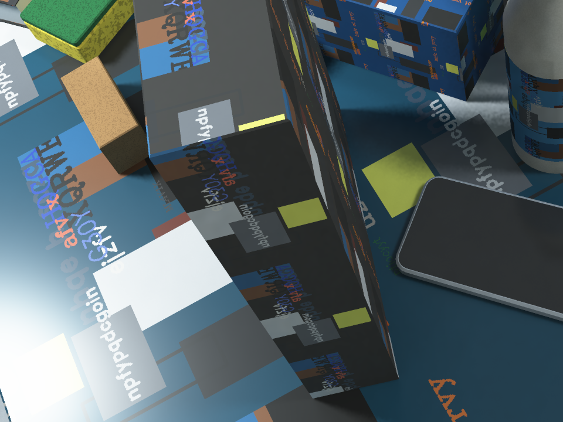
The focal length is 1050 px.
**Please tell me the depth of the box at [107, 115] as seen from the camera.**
69.6 centimetres

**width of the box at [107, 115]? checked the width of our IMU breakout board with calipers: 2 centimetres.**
3 centimetres

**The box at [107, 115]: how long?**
7.8 centimetres

